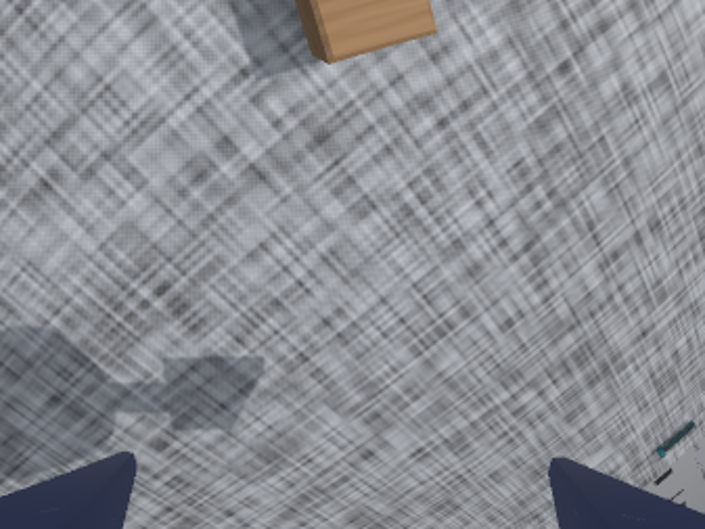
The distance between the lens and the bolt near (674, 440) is 298 mm.
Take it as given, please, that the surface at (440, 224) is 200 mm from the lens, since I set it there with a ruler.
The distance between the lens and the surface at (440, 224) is 200 mm.
